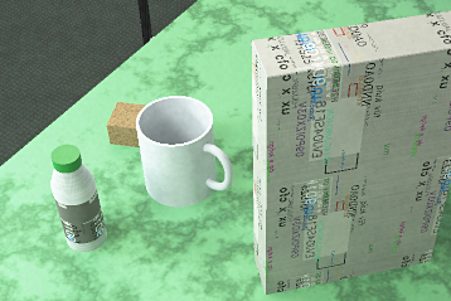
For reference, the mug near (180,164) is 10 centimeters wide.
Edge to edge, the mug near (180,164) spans 10 centimeters.
